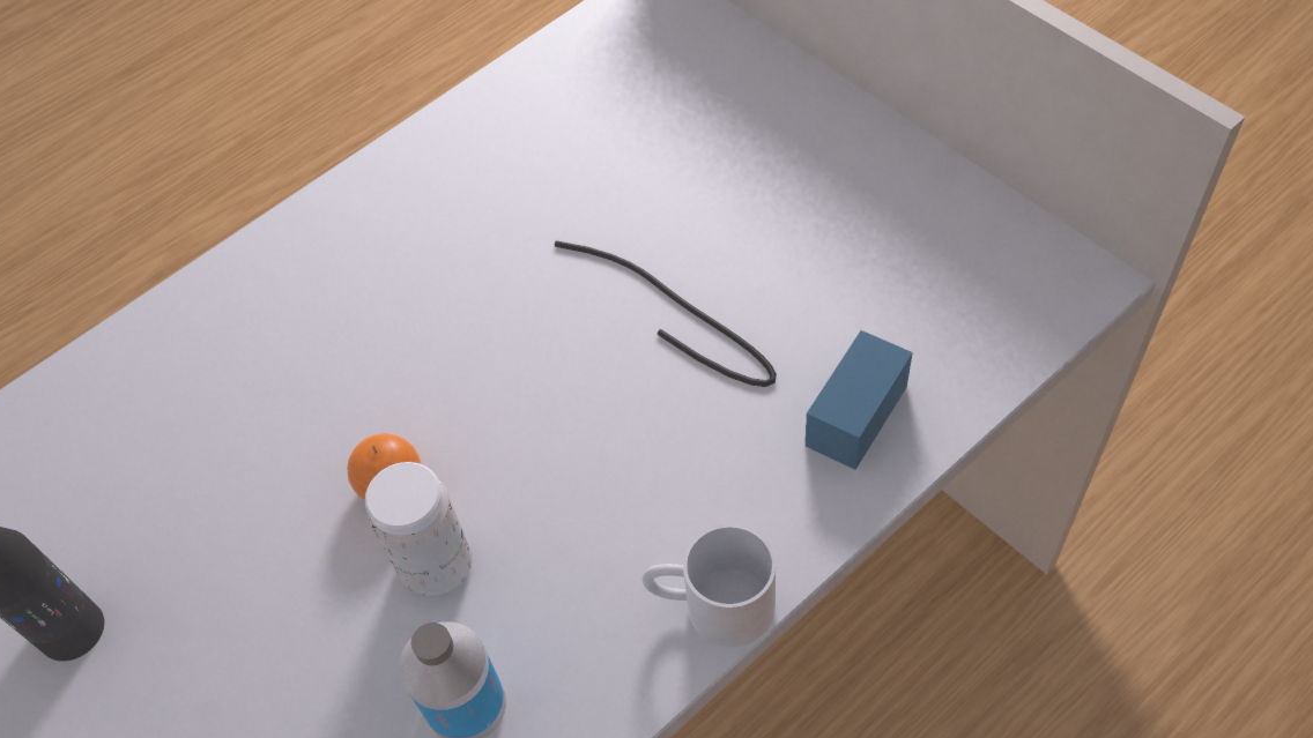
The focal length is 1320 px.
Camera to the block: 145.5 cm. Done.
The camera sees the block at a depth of 145.5 cm.
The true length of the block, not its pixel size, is 14.8 cm.
